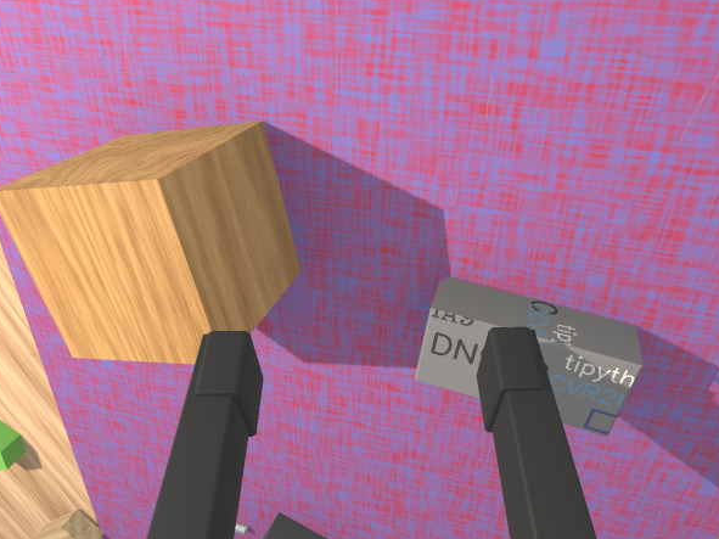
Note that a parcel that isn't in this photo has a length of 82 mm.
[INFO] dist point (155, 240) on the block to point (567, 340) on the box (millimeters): 119
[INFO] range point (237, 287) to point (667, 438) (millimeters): 157
